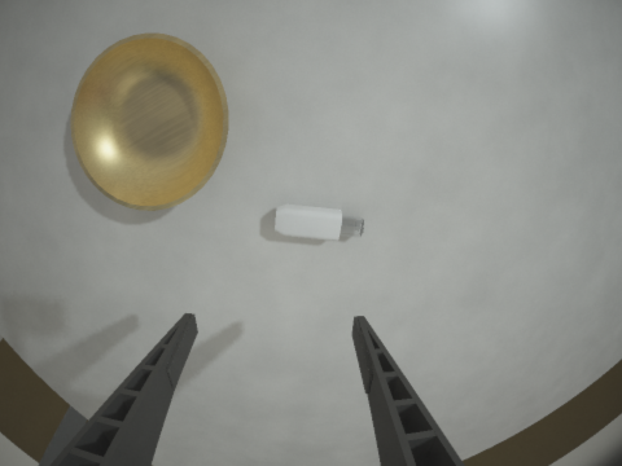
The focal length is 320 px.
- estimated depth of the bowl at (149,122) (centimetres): 17
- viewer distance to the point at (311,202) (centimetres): 20.1
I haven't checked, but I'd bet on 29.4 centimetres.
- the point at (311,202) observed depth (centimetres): 20.1
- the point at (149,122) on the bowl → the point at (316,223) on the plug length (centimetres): 12.3
